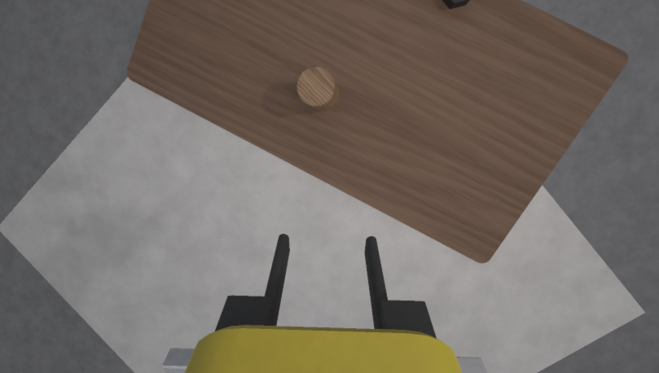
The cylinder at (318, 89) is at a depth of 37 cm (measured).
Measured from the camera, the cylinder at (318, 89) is 37 cm away.
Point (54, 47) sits 121.2 cm from the camera.
